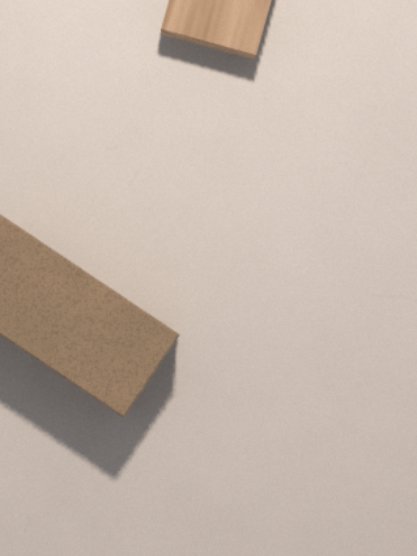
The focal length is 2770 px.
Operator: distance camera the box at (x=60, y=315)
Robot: 1036mm.
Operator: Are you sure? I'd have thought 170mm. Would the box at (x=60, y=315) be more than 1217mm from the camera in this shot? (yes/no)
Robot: No.
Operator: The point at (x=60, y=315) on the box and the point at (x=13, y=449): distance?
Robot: 66mm.
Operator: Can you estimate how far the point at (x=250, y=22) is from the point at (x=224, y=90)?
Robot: 32mm.
